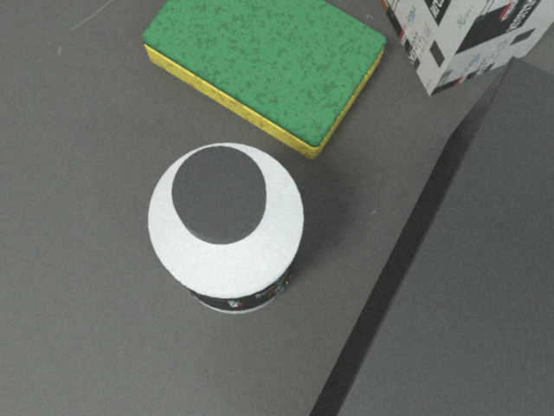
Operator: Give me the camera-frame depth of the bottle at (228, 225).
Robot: Approximately 8.7in.
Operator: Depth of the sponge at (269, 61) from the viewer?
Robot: Looks like 13.5in.
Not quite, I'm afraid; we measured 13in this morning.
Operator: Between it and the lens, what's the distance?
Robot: You said it's 13in.
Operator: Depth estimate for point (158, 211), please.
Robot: That's 9.6in.
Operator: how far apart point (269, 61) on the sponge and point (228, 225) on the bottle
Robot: 5.5in
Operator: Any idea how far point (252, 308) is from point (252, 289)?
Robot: It comes to 2.7in.
